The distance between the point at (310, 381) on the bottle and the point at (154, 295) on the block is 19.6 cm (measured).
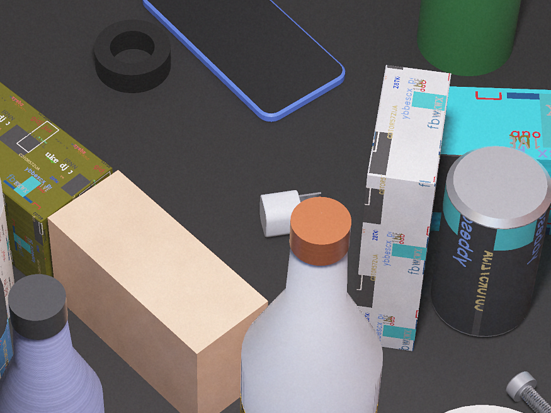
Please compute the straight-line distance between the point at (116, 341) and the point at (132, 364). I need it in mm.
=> 17
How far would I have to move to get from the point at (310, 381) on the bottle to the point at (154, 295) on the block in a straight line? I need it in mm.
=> 196
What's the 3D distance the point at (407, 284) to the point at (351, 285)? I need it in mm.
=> 88
